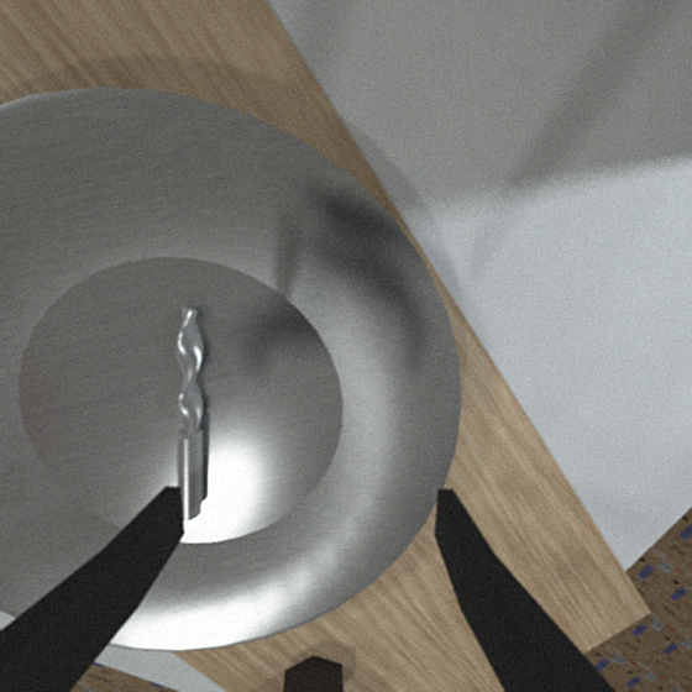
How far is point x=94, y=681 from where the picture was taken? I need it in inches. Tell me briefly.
Measured from the camera, point x=94, y=681 is 53.7 in away.

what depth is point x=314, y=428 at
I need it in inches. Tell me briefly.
Point x=314, y=428 is at a depth of 6.5 in.

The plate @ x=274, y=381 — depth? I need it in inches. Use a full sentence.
The z-distance from the camera to the plate @ x=274, y=381 is 6.2 in.

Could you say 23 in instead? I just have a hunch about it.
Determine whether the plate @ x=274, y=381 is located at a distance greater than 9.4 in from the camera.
no

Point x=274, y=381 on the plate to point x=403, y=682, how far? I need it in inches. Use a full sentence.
The Euclidean distance from point x=274, y=381 on the plate to point x=403, y=682 measures 9.6 in.

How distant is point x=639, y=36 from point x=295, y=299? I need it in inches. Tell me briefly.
The Euclidean distance from point x=295, y=299 to point x=639, y=36 measures 7.6 in.

